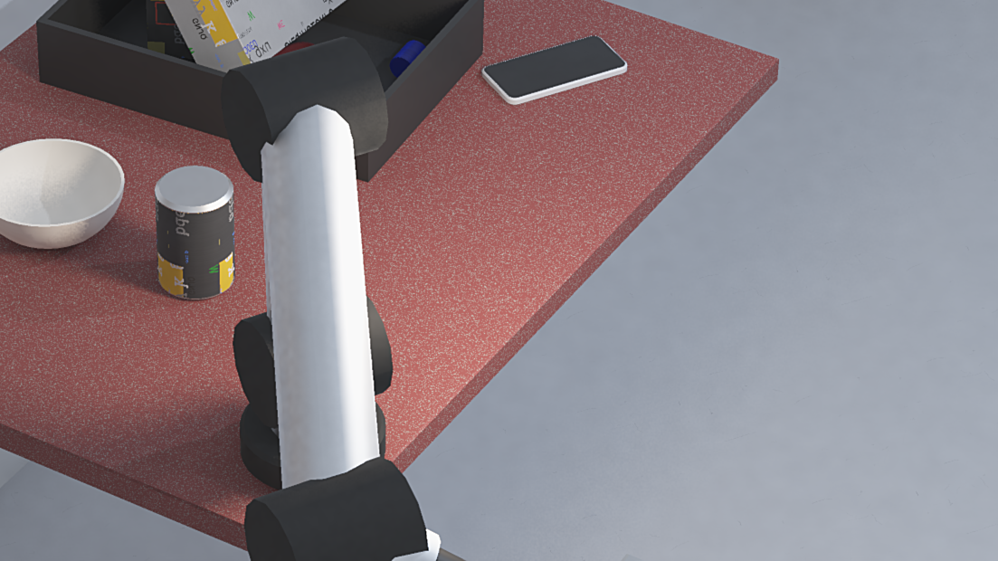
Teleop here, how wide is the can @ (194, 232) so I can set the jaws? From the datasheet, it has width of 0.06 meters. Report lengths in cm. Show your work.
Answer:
True span ≈ 6.0 cm (from the question)
Answer: 6.0 cm
